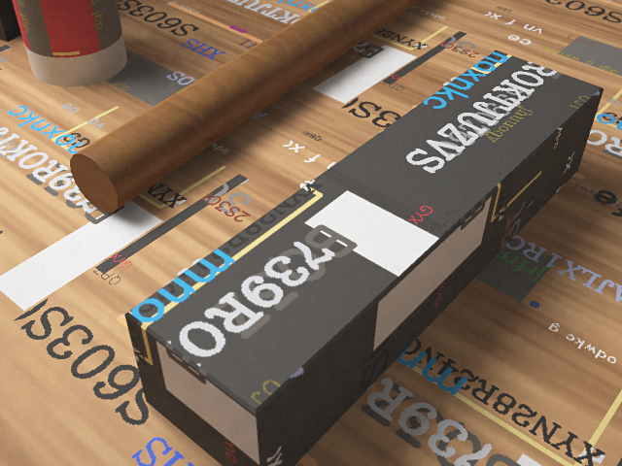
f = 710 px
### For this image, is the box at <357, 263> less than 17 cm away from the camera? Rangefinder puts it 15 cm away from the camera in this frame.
yes

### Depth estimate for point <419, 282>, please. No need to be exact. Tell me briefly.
16 cm.

